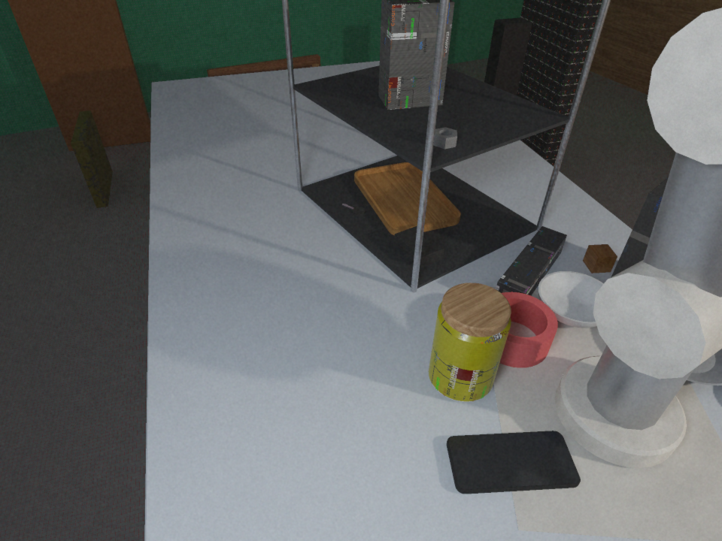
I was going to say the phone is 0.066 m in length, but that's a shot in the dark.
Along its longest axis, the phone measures 0.142 m.
